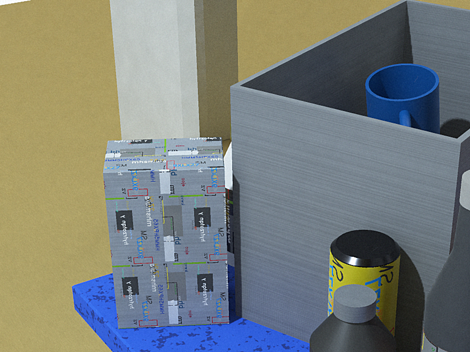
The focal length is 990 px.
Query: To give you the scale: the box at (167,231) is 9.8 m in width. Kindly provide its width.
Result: Roughly 9.8 cm. The 9.8 m figure must have the wrong number or unit.
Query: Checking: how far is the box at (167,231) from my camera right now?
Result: 83.5 cm
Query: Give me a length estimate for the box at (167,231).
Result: 16.6 cm
